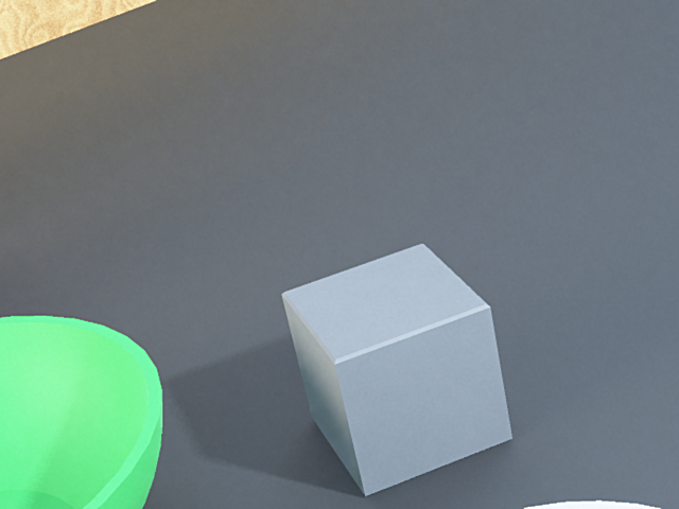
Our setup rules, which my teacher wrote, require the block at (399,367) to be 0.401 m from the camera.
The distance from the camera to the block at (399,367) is 0.319 m.
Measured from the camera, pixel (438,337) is 0.32 m away.
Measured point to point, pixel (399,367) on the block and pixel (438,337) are 0.011 m apart.
